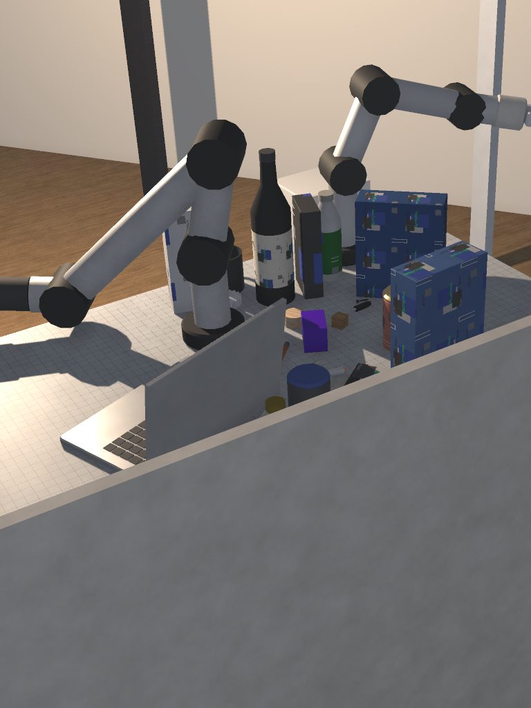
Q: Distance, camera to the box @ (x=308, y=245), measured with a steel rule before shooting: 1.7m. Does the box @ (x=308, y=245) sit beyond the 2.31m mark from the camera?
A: No.
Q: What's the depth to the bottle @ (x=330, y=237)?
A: Depth: 1.76m.
